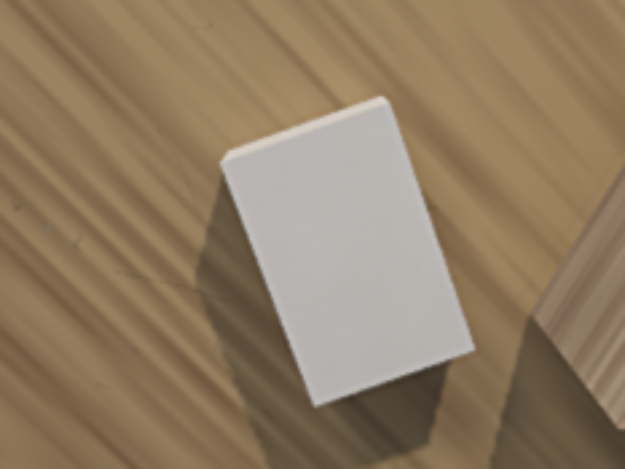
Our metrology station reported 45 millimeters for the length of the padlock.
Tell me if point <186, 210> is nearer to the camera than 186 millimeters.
nope

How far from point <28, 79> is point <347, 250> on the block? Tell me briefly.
About 72 millimeters, straight-line.

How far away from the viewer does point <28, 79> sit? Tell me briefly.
Estimated at 216 millimeters.

